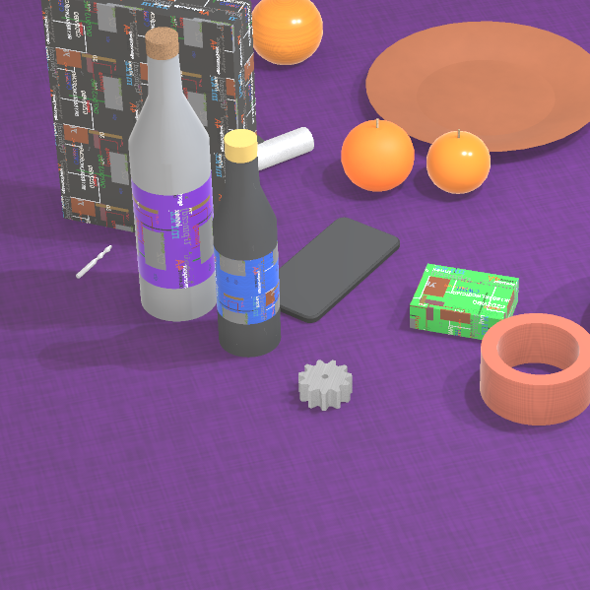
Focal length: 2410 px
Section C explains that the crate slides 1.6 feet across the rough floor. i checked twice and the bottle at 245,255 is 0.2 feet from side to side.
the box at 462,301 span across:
0.3 feet
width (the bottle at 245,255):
0.2 feet
